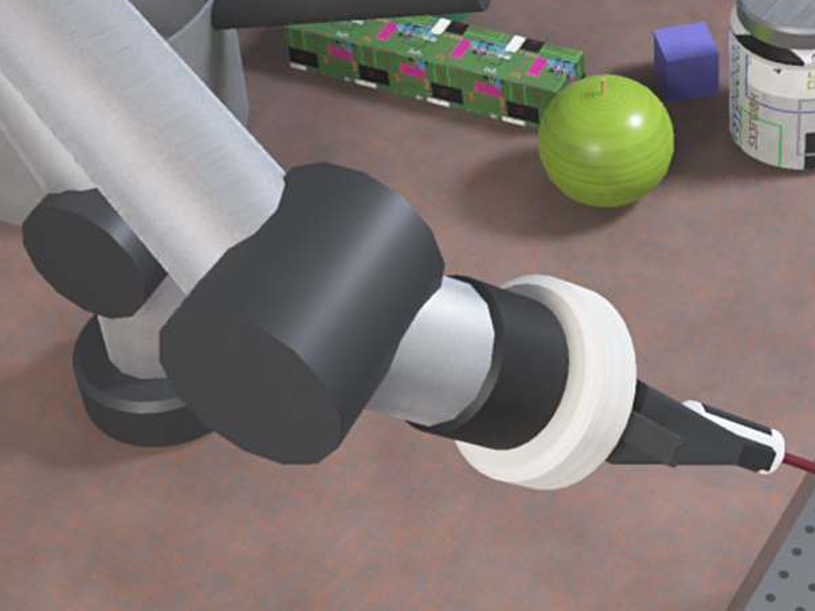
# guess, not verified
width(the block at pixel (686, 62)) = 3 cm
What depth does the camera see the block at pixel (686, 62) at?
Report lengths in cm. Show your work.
Physical span ≈ 4.0 cm
Edges: (655, 67), (717, 57)
Span in pixels = sqrt((717 - 655)^2 + (67 - 57)^2) = 63 px
Focal length ≈ 1880 px
Depth = focal length * physical span / span in pixels = 1880 * 4.0 / 63 = 119.4 cm
